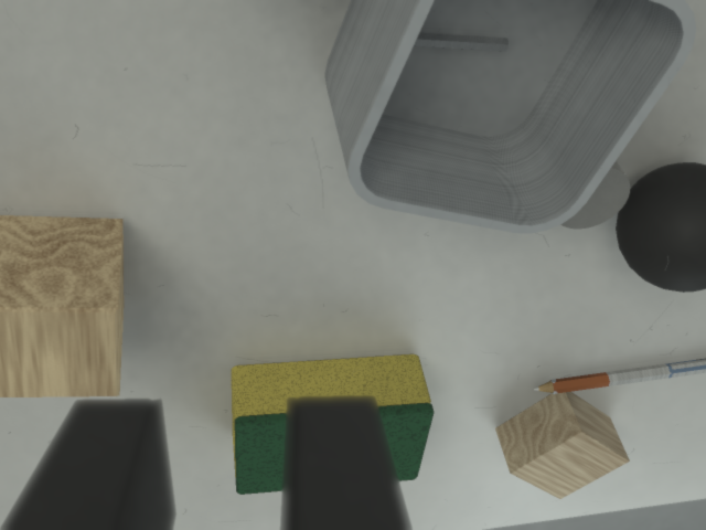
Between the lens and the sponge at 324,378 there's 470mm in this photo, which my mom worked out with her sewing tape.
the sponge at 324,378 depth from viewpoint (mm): 470
